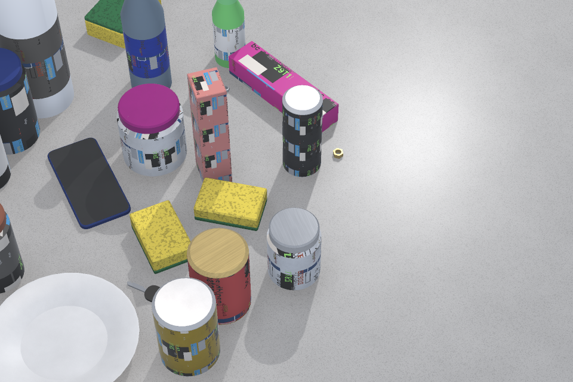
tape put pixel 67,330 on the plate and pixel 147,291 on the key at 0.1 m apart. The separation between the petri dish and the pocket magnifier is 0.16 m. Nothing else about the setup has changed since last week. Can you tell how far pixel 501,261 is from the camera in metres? 1.33 m.
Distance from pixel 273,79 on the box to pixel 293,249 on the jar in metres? 0.31 m.
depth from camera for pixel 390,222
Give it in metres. 1.37 m.
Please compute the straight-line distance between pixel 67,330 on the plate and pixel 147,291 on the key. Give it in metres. 0.1 m.
